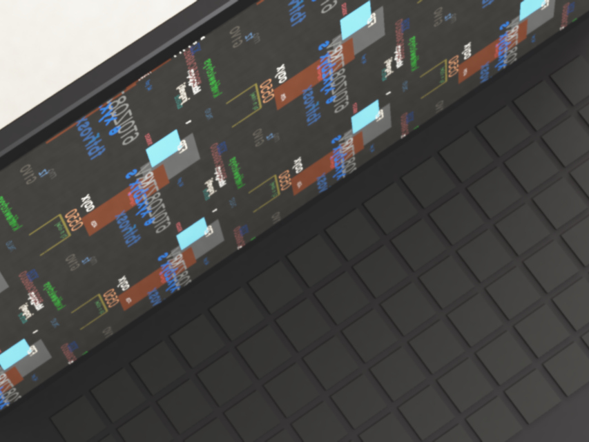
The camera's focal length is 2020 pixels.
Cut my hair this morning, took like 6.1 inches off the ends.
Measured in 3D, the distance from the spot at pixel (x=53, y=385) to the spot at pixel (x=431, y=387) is 5.9 inches.
